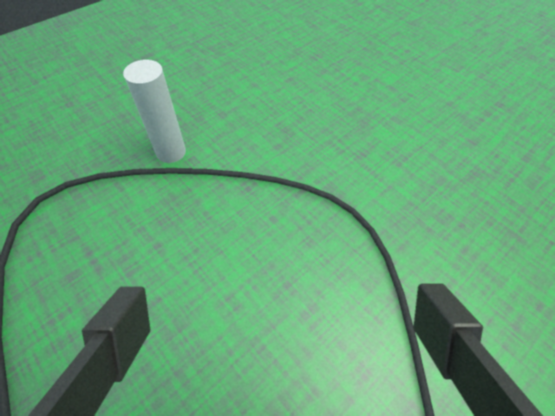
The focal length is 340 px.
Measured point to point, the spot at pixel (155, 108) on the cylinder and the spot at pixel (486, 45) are 14.9 inches apart.
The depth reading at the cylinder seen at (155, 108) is 9.5 inches.
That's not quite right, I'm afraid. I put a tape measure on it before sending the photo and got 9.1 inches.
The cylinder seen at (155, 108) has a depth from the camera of 9.1 inches.
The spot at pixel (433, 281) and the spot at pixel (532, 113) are 8.3 inches apart.
